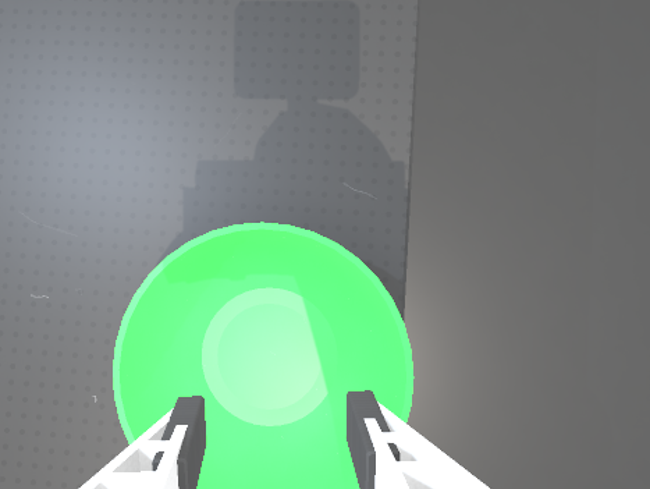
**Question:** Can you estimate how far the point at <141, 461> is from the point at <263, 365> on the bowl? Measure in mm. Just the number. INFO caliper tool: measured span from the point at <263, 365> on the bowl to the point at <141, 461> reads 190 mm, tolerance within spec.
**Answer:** 190

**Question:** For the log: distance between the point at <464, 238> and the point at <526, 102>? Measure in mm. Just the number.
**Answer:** 470

